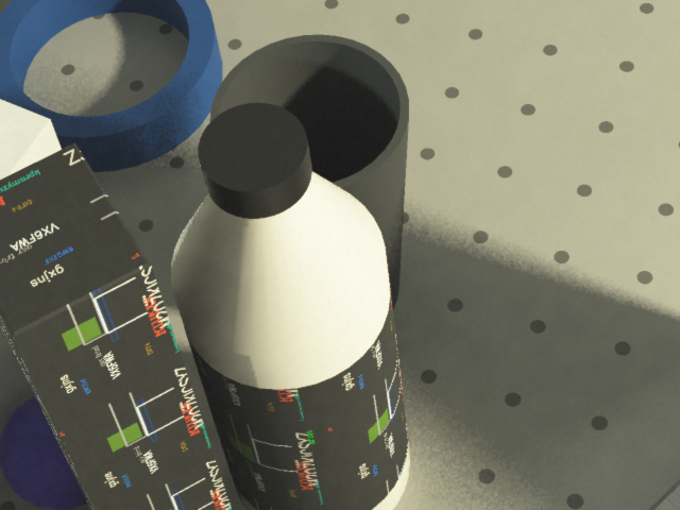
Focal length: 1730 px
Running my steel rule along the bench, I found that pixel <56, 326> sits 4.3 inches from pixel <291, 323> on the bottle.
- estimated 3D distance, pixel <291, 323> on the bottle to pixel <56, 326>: 4.3 inches
